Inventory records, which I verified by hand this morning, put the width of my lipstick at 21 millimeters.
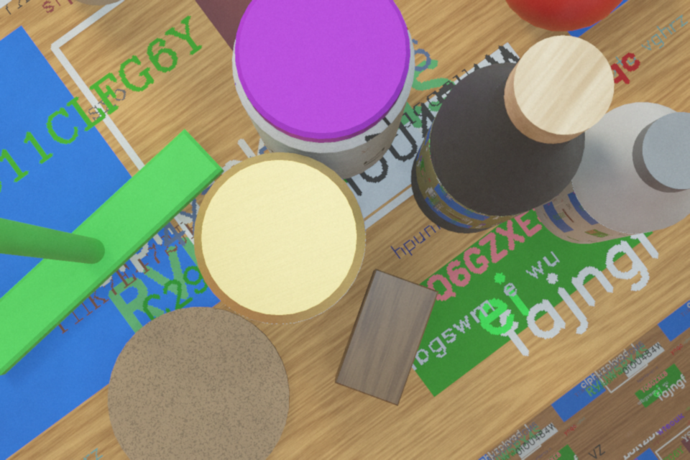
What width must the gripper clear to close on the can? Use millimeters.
73

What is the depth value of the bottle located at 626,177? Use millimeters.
383

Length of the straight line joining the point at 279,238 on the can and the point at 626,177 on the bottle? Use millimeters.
146

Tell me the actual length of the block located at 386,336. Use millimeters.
59

